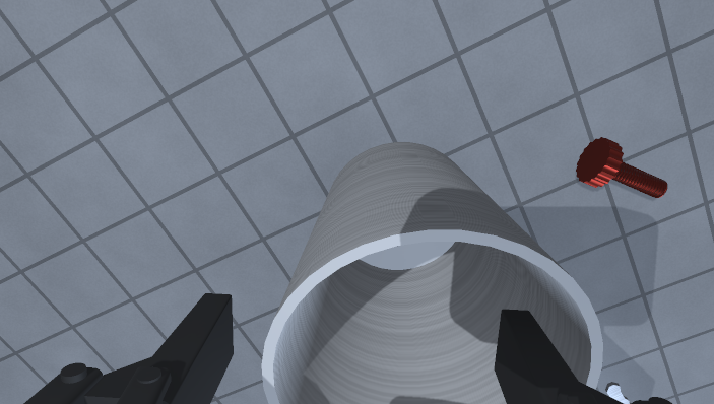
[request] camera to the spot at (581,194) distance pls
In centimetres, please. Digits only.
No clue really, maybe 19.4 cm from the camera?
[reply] 22.3
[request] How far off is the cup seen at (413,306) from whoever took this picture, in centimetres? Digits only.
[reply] 21.5
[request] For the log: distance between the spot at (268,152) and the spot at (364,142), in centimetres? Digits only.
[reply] 3.9
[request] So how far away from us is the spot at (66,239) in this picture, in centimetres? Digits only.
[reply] 22.9
